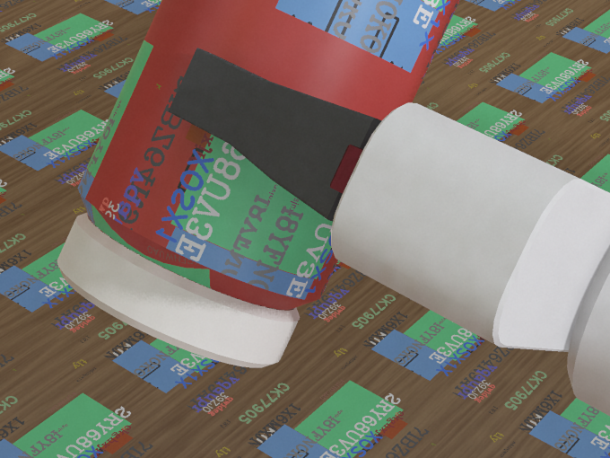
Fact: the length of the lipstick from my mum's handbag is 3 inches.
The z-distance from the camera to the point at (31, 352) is 55 inches.
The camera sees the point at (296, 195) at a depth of 11 inches.
